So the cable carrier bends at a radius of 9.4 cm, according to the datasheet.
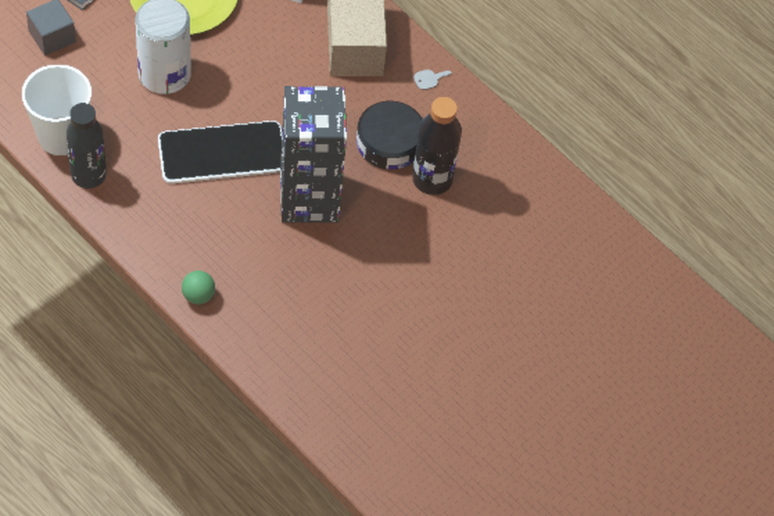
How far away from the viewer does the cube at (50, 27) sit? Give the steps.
True span ≈ 5.3 cm
Opposite edges: (31, 35), (70, 18)
Span in the image = √((70 - 31)² + (35 - 18)²) = 43 px
Focal length ≈ 2060 px
Depth = focal length · true span / span in the image = 2060 · 5.3 / 43 = 253.9 cm
